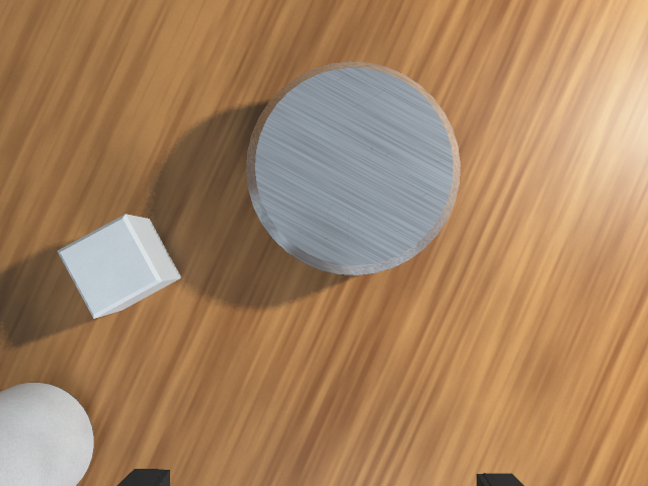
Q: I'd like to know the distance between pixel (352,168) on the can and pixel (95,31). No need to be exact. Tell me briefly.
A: 5 inches or so.
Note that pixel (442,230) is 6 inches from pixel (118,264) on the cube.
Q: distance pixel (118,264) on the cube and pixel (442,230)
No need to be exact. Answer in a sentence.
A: It's 6 inches, as stated.
